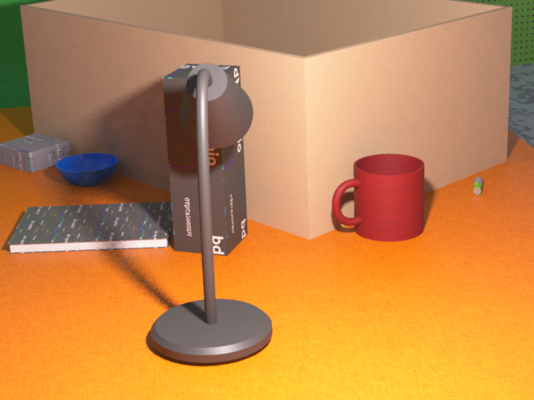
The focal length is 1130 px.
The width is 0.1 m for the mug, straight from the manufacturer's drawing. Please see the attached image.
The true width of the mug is 0.1 m.
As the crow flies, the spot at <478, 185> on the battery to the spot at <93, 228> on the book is 0.5 m.
